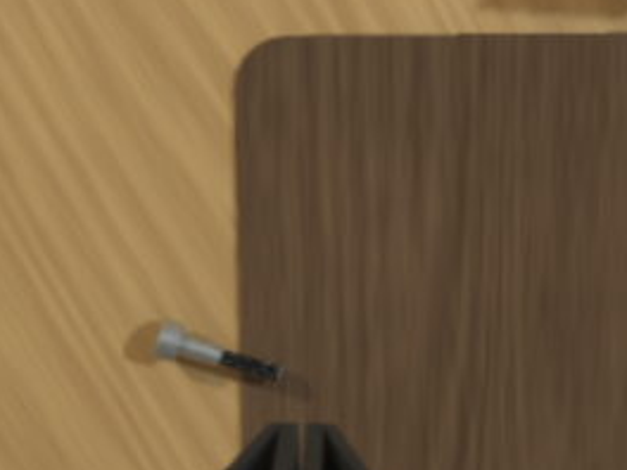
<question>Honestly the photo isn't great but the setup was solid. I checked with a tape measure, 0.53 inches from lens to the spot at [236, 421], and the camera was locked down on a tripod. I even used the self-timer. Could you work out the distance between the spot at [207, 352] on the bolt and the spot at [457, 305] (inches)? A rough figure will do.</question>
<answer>around 2 inches</answer>
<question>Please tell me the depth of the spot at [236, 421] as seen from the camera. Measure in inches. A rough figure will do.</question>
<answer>Roughly 12 inches. The 0.53 inches figure must have the wrong number or unit.</answer>
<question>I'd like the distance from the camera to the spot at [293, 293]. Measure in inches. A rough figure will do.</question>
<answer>around 12 inches</answer>
